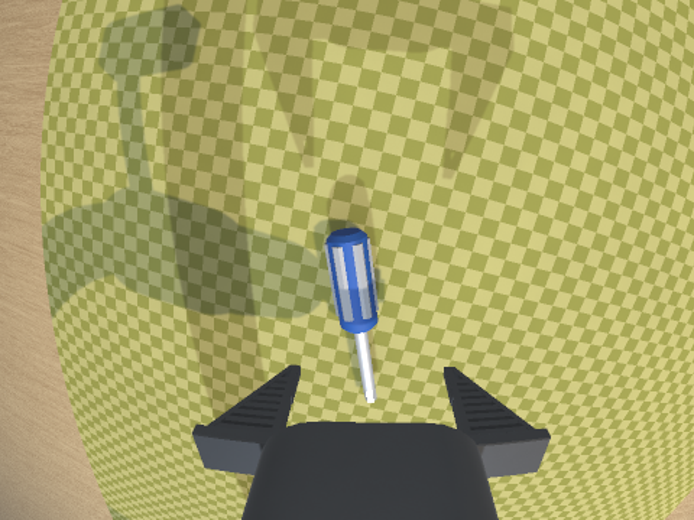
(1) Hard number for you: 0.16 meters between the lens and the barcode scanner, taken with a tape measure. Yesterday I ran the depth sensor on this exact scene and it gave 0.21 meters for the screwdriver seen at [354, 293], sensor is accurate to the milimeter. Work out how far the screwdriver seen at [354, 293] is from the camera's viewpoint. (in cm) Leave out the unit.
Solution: 21
